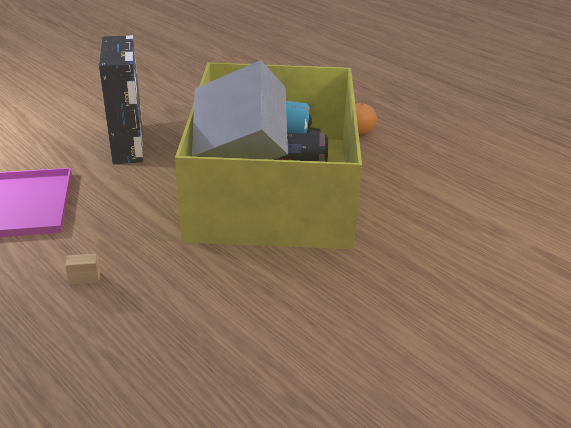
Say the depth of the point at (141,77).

Approximately 176 cm

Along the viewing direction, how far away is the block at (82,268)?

Approximately 107 cm

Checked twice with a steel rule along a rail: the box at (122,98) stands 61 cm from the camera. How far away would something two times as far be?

122 cm

